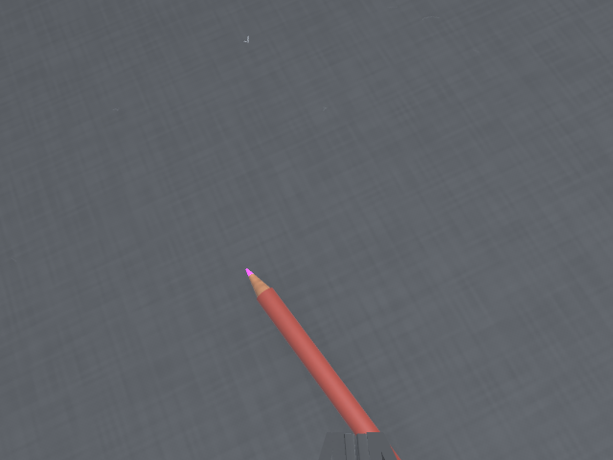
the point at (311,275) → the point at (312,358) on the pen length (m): 0.036
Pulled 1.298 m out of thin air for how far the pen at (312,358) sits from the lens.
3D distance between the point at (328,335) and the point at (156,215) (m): 0.094
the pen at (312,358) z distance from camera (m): 0.222
